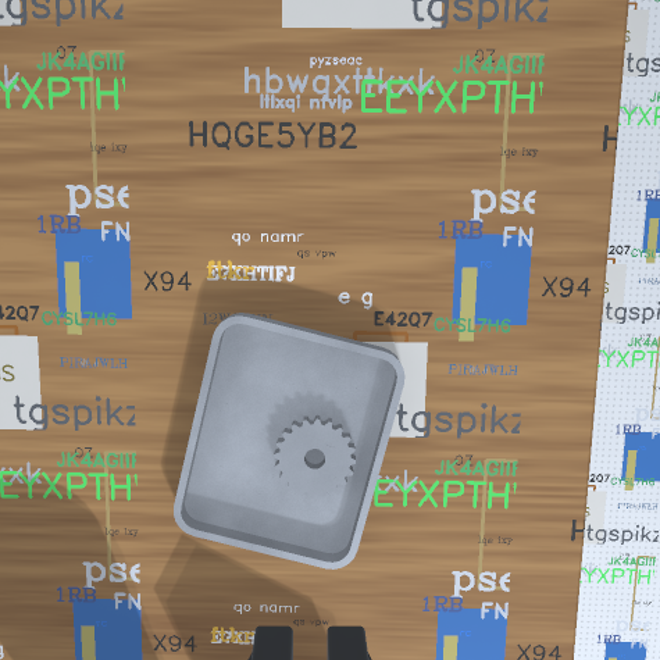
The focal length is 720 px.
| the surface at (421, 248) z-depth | 389 mm |
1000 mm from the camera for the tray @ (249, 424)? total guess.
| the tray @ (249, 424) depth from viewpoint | 400 mm |
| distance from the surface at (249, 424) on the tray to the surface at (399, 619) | 147 mm |
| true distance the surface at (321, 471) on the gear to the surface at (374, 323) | 87 mm |
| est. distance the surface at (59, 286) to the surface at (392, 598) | 260 mm |
